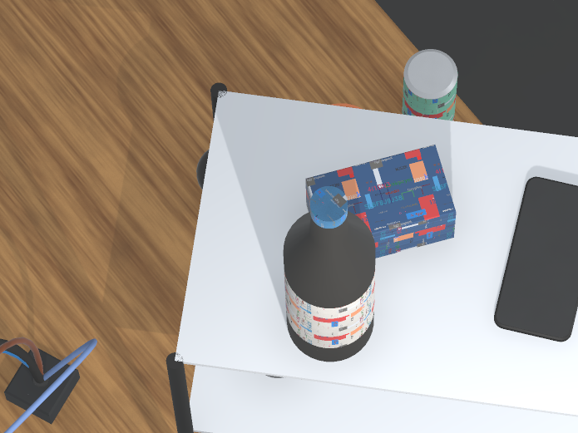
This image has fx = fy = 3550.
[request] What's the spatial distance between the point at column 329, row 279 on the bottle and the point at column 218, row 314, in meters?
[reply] about 0.2 meters
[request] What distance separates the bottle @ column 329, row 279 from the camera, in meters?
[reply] about 2.9 meters
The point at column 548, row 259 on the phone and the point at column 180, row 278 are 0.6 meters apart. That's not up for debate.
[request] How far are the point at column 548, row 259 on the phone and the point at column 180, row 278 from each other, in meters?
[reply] 0.6 meters
